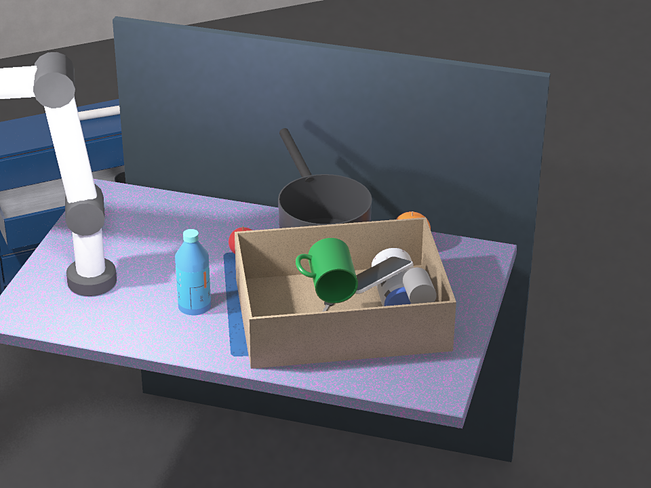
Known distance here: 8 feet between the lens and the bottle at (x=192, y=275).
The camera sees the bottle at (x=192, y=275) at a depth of 8 feet.
